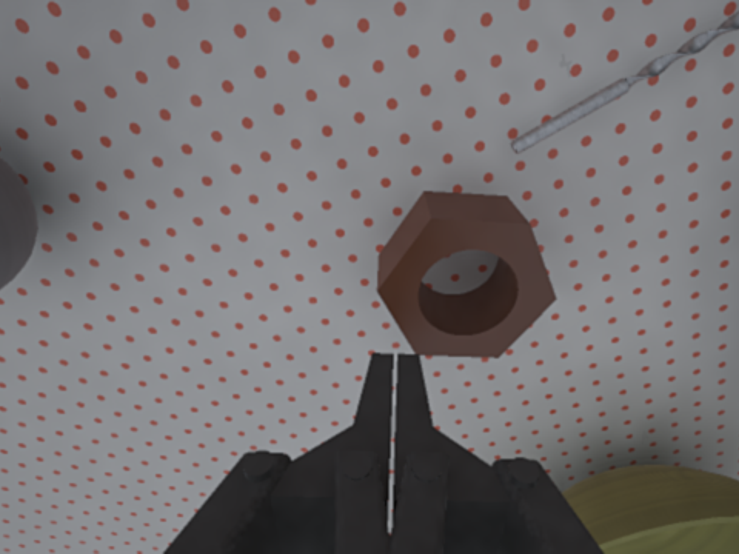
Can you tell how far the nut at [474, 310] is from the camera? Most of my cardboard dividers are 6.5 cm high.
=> 11 cm
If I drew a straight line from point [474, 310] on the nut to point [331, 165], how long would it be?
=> 5.4 cm
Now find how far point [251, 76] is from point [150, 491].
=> 16.5 cm
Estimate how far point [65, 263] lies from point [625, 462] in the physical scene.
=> 20.7 cm
